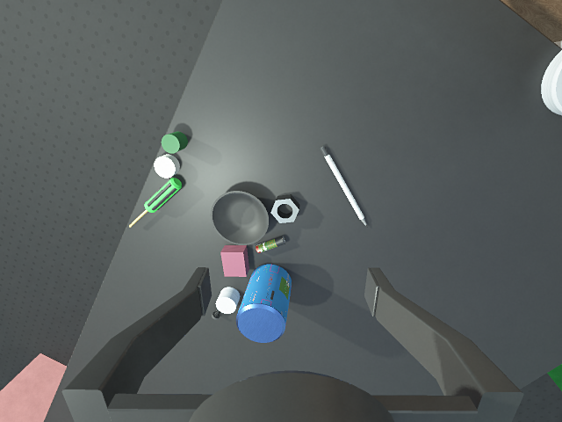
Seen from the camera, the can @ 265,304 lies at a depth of 41 cm.
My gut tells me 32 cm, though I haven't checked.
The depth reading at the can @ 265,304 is 41 cm.
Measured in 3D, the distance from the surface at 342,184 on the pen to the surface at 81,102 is 118 cm.
